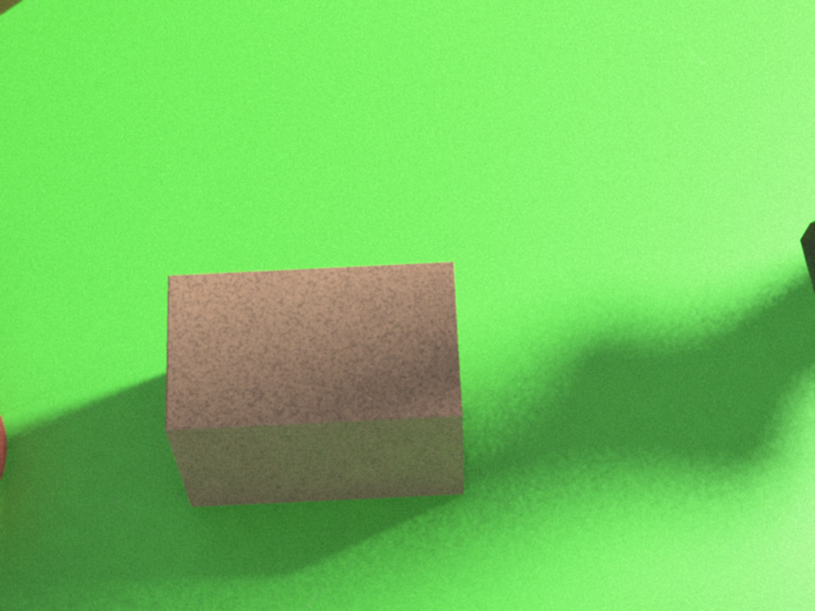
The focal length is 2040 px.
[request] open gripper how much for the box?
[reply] around 11.8 cm
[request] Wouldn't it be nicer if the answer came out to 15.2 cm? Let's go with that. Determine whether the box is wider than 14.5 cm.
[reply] no
